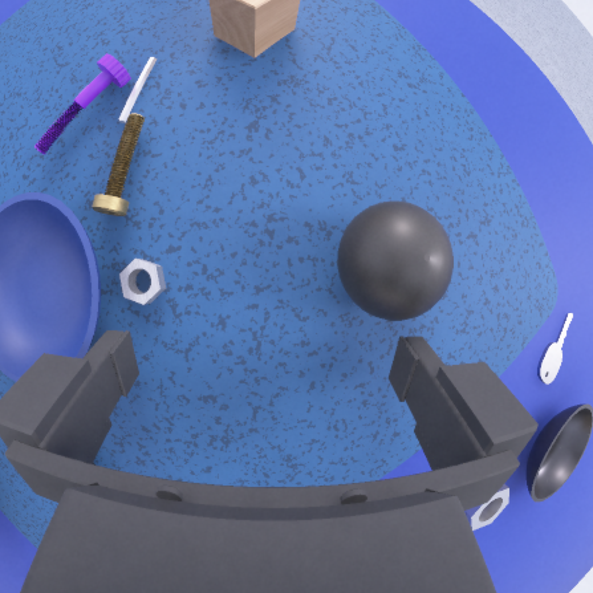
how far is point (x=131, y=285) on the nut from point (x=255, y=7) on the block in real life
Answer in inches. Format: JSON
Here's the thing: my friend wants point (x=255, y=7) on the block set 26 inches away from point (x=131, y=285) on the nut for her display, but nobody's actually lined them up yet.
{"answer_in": 4.9}
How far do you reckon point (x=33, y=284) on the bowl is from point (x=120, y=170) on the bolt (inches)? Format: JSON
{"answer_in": 2.7}
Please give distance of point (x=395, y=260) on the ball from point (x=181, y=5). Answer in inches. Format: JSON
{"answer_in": 7}
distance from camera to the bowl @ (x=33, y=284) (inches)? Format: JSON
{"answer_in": 4}
